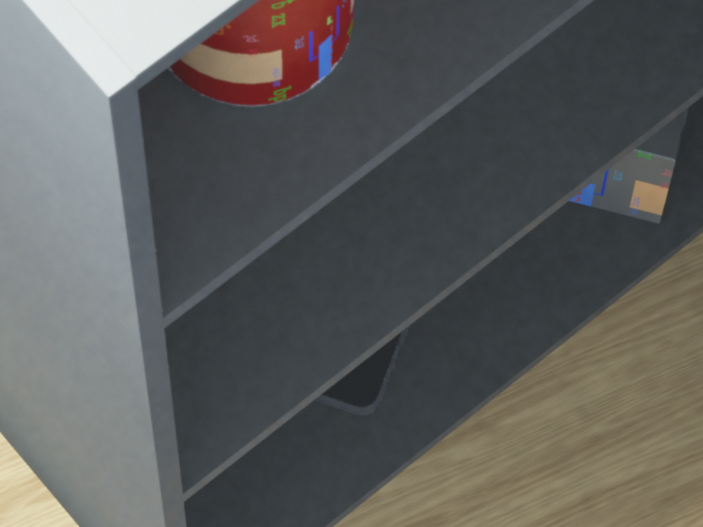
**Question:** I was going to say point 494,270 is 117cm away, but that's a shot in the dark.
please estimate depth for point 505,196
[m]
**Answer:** ~1.43m

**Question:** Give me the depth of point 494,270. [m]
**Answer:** ~1.64m

